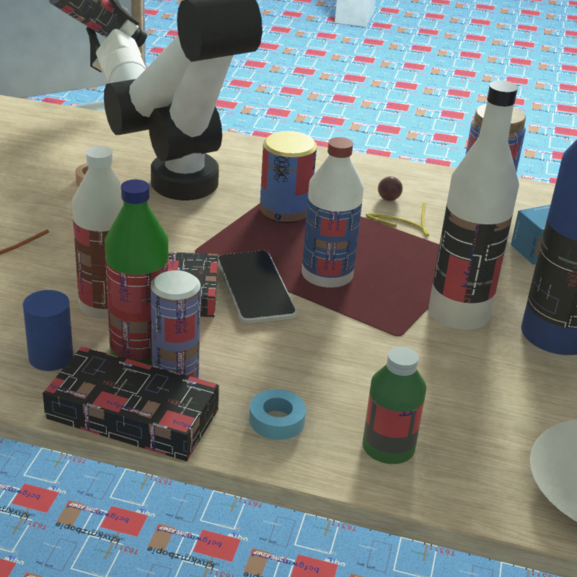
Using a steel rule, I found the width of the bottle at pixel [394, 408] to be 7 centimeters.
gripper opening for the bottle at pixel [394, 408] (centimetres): 7
